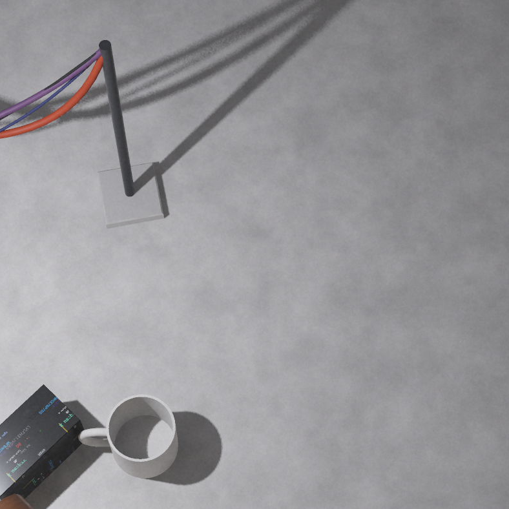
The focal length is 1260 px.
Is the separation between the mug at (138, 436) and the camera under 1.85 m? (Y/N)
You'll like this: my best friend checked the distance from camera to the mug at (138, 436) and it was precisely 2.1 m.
N
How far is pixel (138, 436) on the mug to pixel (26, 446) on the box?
0.2 m
